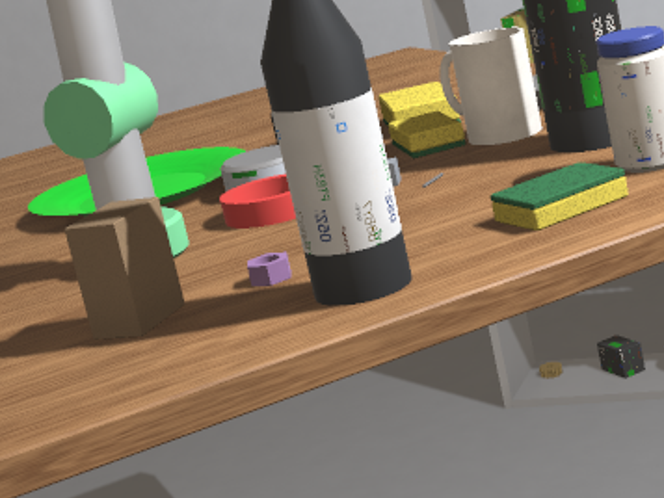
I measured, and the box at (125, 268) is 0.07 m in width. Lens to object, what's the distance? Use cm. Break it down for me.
True size ≈ 7.0 cm (given)
Endpoints: (79, 281), (171, 257)
Apparent size = √((171 - 79)² + (281 - 257)²) = 95 px
Focal length ≈ 1520 px
Distance = focal length × true size / apparent size = 1520 × 7.0 / 95 = 112.0 cm
